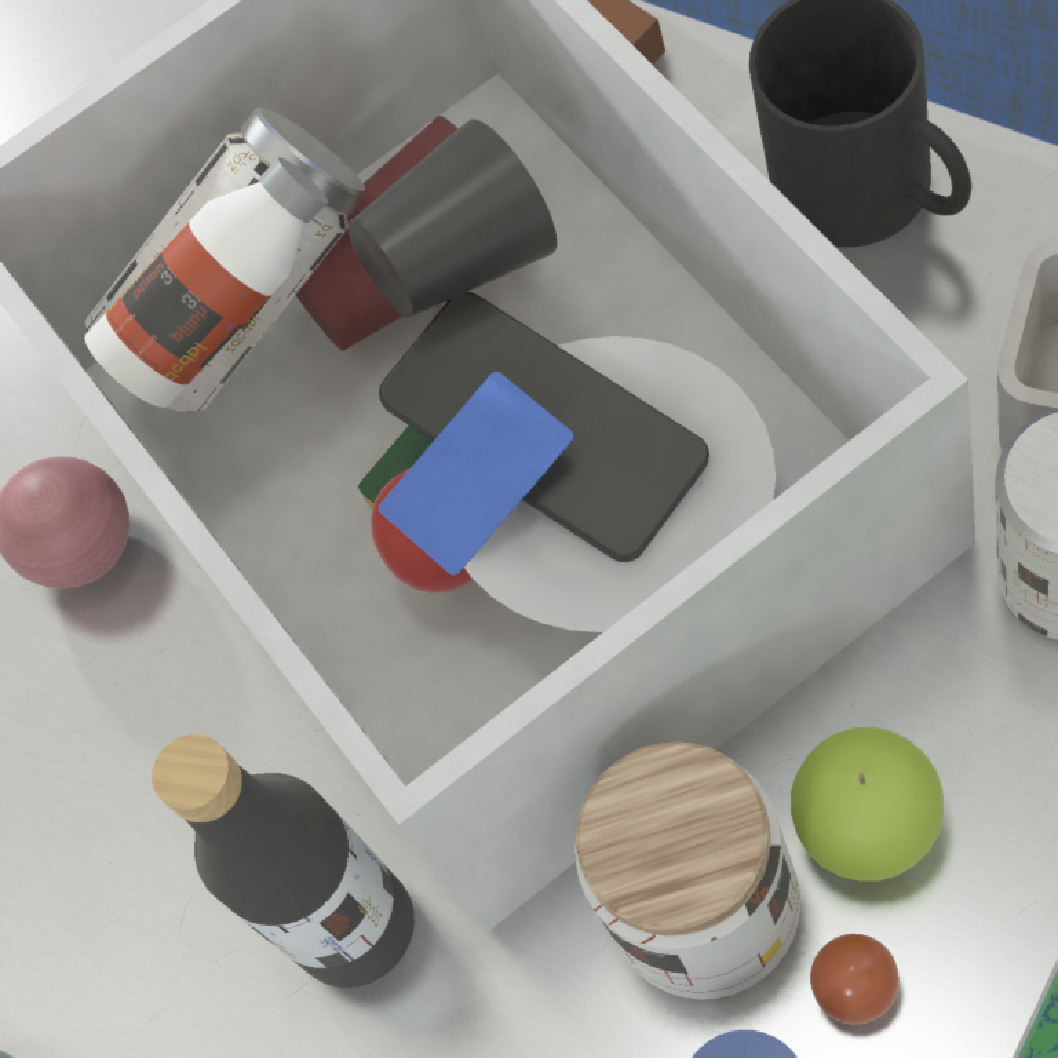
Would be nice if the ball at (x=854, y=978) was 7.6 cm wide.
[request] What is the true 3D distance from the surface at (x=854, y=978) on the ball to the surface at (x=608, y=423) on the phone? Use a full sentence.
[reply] Between the surface at (x=854, y=978) on the ball and the surface at (x=608, y=423) on the phone, the distance is 28.1 cm.
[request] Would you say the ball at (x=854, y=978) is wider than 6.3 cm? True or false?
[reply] False.
